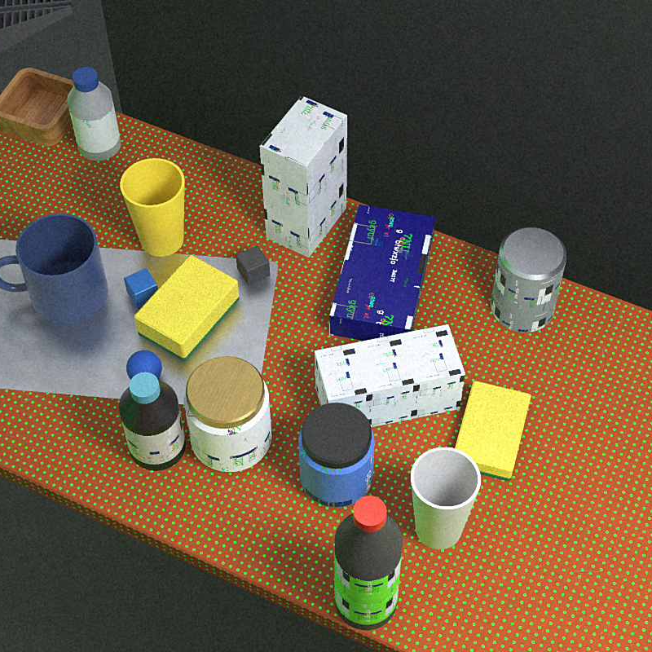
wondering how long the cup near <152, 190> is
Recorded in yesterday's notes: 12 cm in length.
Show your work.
Real size ≈ 12.0 cm (your figure)
So the length is 12.0 cm.
